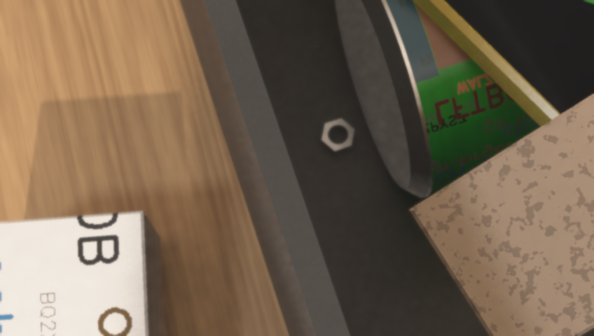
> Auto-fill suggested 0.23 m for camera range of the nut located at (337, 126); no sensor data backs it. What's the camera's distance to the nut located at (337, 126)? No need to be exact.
0.35 m.
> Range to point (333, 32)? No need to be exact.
0.36 m.
